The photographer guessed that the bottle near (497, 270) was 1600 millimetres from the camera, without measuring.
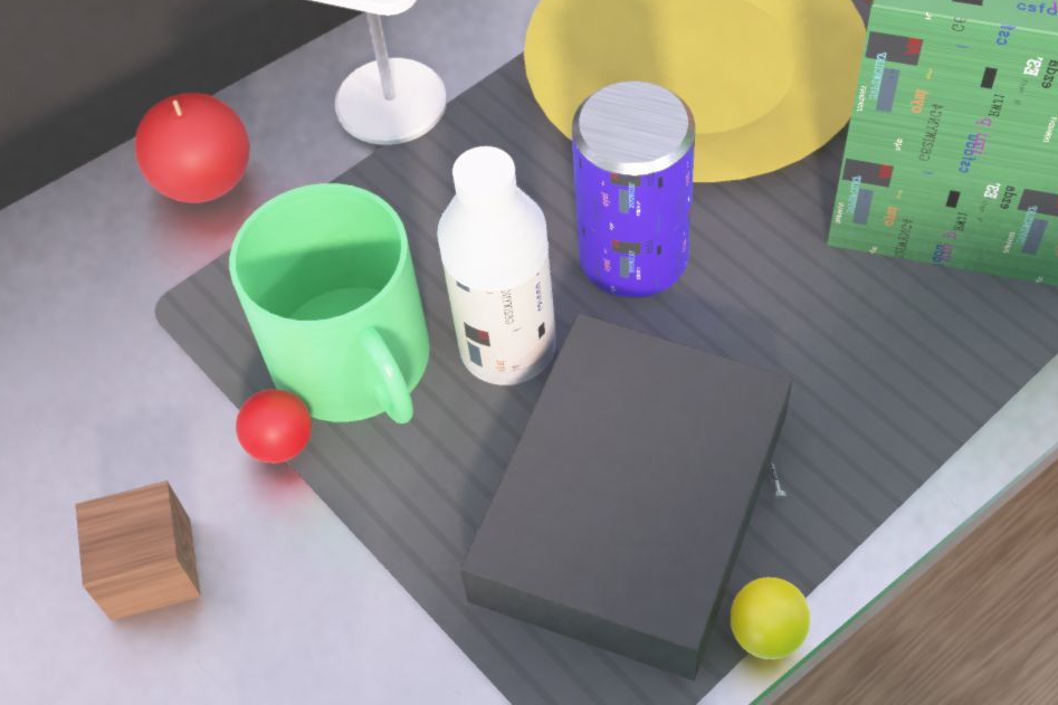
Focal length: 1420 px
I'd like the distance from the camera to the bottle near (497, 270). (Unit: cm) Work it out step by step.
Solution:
Physical span ≈ 5.4 cm
Endpoints: (444, 270), (549, 260)
Span in pixels = √((549 − 444)² + (270 − 260)²) = 105 px
Distance = focal length × physical span ÷ span in pixels = 1420 × 5.4 ÷ 105 = 73.0 cm
